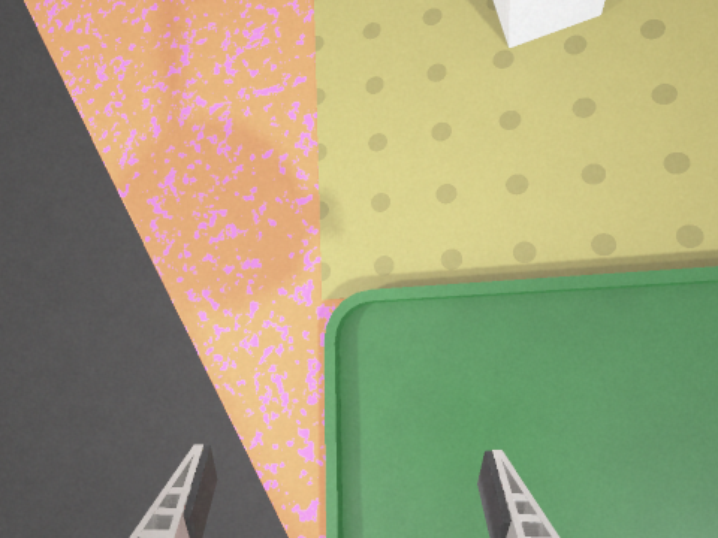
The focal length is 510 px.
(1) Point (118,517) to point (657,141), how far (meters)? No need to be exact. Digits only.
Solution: 1.29
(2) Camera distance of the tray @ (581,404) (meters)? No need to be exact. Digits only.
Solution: 0.26
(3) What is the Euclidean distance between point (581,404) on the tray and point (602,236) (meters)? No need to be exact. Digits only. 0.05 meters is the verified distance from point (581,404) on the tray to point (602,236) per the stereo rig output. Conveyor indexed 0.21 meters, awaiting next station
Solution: 0.05
